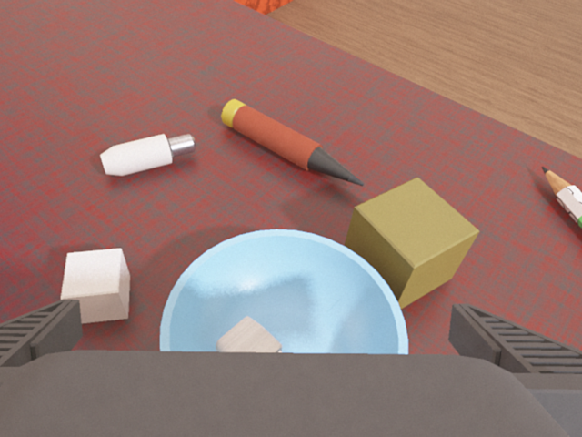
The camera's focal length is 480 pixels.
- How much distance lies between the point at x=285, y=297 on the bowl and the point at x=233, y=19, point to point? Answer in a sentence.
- A string stretched from the point at x=285, y=297 on the bowl to the point at x=233, y=19 would measure 23.8 centimeters.
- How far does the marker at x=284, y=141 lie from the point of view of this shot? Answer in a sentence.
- Relative to the camera, the marker at x=284, y=141 sits at a depth of 24.1 centimeters.
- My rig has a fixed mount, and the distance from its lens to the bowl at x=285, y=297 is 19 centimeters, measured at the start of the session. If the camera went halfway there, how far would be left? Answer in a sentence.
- Going by the figure you gave, it's 9.5 centimeters.
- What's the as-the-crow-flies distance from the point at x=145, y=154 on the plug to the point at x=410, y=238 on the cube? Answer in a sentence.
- The straight-line distance between the point at x=145, y=154 on the plug and the point at x=410, y=238 on the cube is 13 centimeters.
